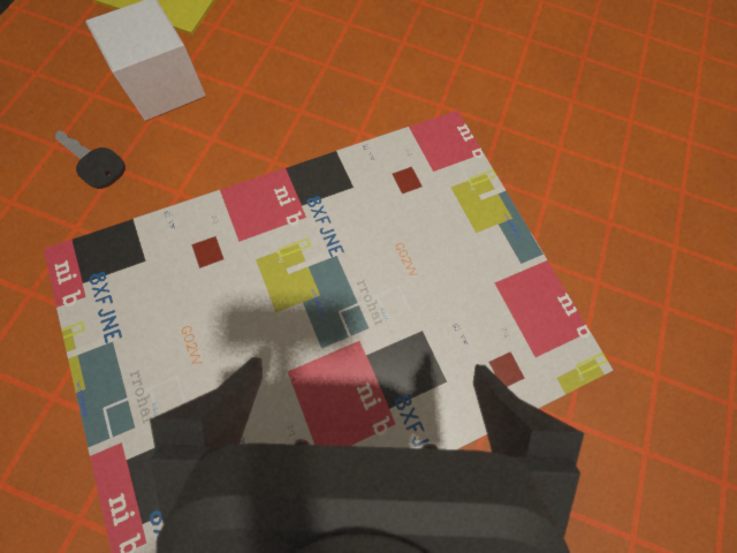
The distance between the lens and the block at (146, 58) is 10 inches.
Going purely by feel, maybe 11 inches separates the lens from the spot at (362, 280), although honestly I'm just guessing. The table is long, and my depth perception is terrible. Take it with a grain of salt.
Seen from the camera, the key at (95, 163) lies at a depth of 11 inches.
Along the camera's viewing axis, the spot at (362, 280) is 10 inches out.
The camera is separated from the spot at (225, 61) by 12 inches.
